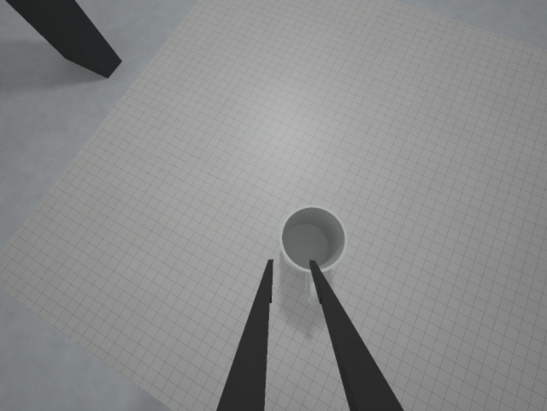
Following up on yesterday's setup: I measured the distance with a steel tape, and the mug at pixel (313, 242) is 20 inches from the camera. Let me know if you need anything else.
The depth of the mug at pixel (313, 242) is 20 inches.
